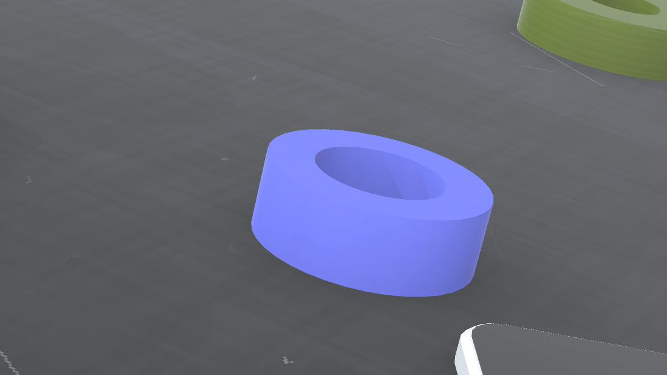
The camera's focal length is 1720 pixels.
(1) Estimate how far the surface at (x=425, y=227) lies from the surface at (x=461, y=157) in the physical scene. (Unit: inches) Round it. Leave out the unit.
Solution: 4
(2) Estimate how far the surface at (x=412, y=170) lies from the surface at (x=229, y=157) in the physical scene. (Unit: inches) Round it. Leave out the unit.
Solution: 2
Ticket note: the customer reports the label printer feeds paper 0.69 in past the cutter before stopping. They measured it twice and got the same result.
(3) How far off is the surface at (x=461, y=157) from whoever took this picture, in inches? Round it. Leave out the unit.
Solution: 19
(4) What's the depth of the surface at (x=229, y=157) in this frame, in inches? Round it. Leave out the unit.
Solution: 18
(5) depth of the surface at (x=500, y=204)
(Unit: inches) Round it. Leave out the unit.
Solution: 18
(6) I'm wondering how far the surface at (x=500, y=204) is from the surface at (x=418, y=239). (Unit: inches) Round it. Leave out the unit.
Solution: 3
